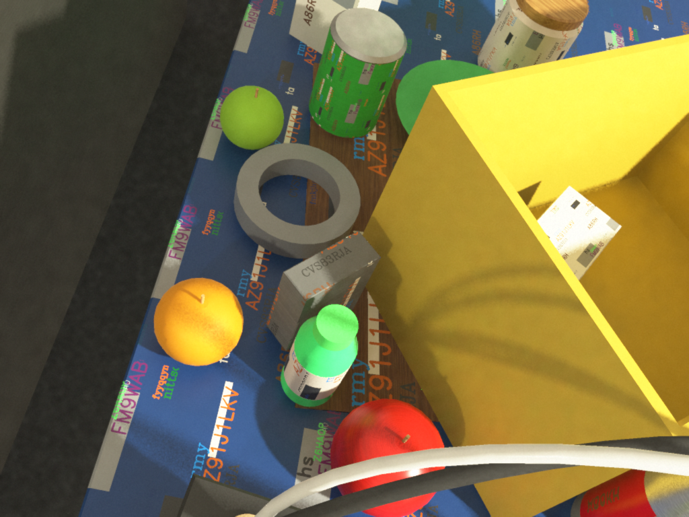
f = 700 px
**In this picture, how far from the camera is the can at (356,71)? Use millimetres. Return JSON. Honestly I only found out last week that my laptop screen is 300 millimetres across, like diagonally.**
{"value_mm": 640}

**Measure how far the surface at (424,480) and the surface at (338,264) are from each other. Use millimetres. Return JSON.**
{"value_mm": 267}

